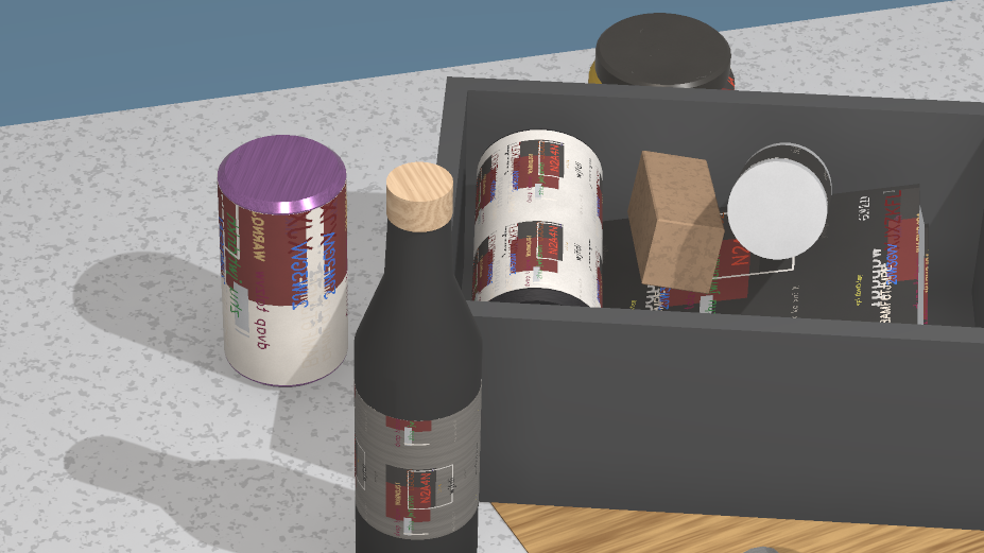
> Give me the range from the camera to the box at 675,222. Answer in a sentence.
I'd estimate 5.1 feet.
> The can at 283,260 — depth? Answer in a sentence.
It's roughly 5.2 feet from the lens.
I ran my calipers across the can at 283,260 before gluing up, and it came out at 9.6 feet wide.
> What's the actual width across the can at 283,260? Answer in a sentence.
About 0.2 feet, going by the photo. Is 9.6 feet a typo?
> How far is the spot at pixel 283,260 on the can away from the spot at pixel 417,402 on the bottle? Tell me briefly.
approx 0.6 feet
